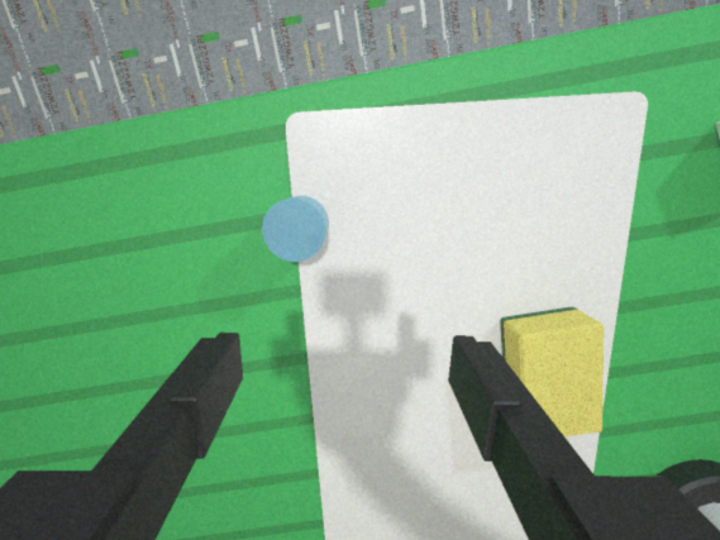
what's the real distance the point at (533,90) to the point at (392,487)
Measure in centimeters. Straight-line distance, the point at (533,90) to the point at (392,487): 33.3 centimetres.
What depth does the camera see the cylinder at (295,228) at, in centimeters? Seen from the camera, the cylinder at (295,228) lies at a depth of 22.5 centimetres.
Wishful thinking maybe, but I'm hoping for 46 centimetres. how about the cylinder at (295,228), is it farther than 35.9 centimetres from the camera no
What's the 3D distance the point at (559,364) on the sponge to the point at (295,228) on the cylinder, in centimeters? In the real scene, the point at (559,364) on the sponge and the point at (295,228) on the cylinder are separated by 20.3 centimetres, point to point.
